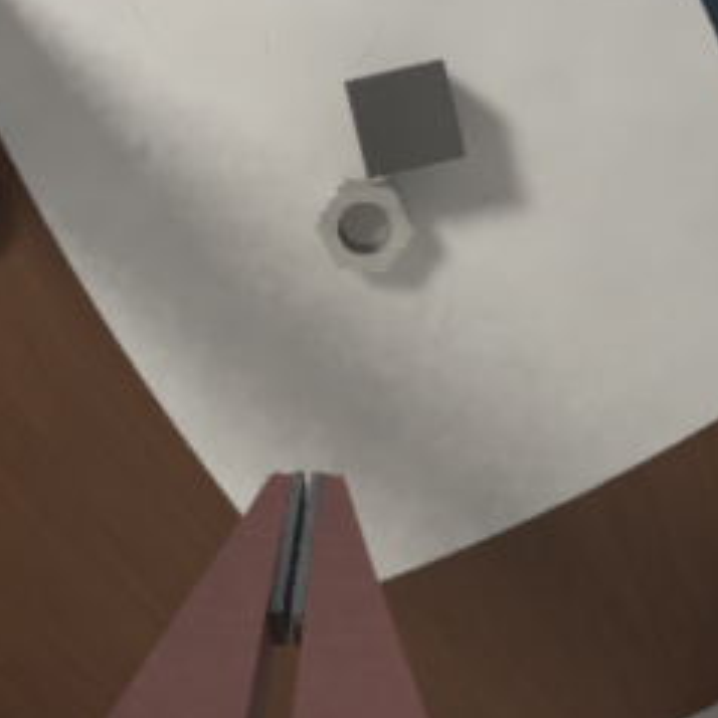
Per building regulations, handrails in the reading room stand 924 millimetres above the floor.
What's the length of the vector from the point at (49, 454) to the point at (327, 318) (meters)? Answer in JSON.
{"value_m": 0.2}
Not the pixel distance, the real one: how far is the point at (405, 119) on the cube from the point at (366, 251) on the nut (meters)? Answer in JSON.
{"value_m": 0.069}
